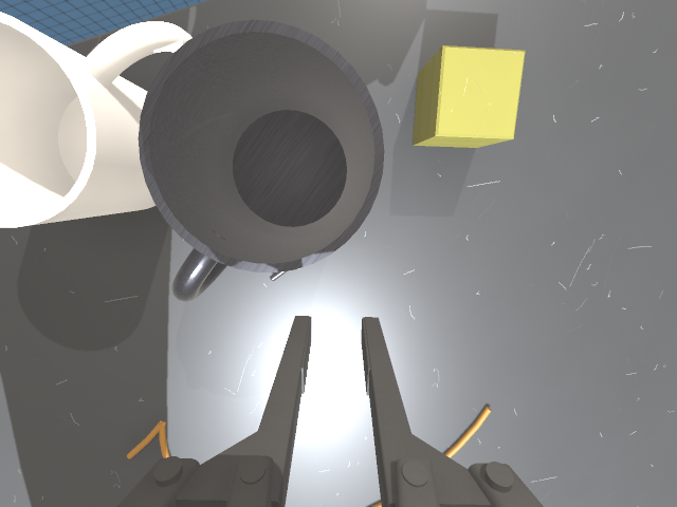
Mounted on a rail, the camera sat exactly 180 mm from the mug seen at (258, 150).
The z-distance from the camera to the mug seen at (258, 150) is 180 mm.
